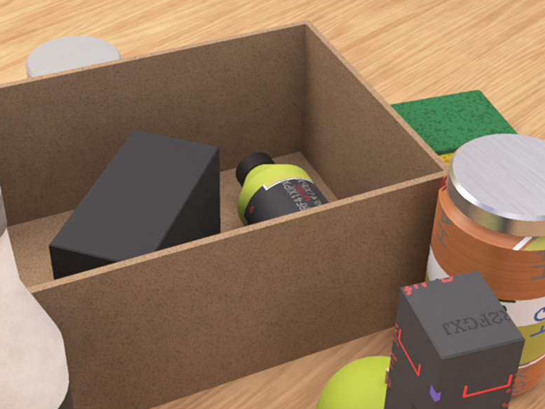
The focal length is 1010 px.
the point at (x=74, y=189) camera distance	29.2 inches
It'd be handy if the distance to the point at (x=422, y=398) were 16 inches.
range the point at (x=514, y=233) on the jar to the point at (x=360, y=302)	5.2 inches
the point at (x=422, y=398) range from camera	17.2 inches
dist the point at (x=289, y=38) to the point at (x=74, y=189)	7.6 inches
